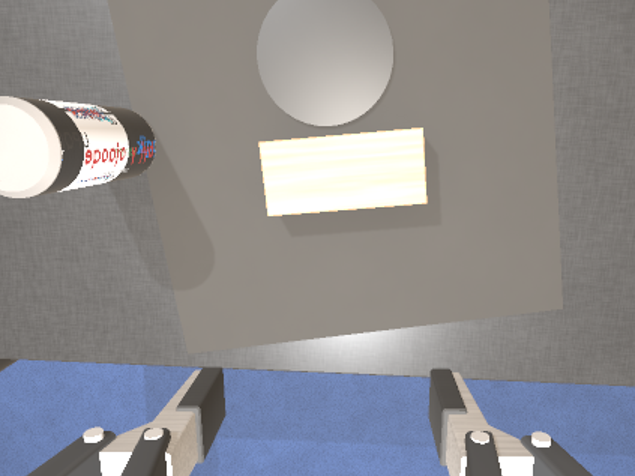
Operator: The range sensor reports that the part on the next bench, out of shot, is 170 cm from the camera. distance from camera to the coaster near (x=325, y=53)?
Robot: 37.8 cm.
